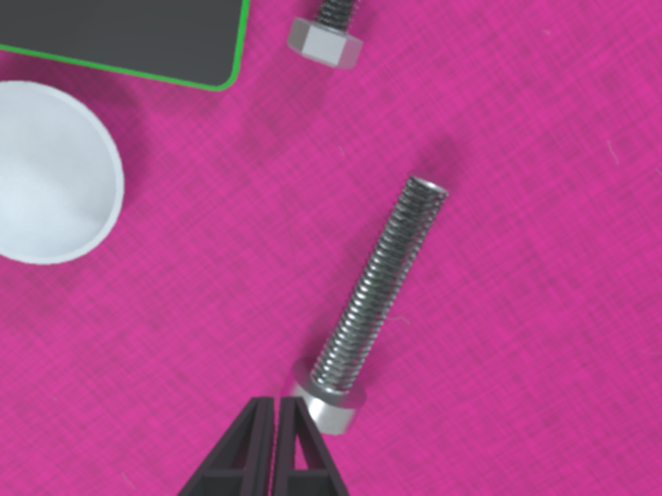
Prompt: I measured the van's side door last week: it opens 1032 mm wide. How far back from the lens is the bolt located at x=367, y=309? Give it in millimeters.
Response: ~319 mm.

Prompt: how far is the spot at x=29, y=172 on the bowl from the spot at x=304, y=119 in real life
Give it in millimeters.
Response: ~125 mm.

